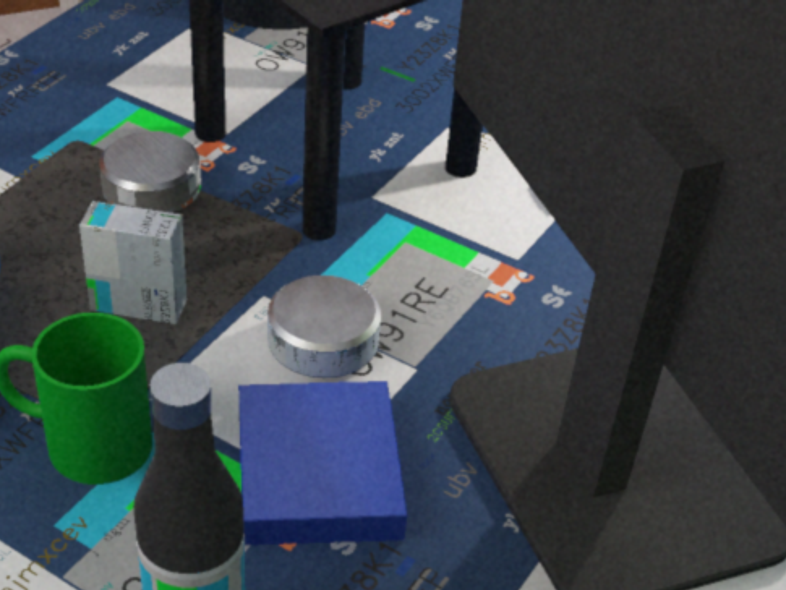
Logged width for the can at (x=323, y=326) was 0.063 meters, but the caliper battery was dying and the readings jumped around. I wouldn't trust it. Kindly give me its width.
0.083 meters
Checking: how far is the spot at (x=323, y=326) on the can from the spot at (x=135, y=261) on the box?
0.149 meters
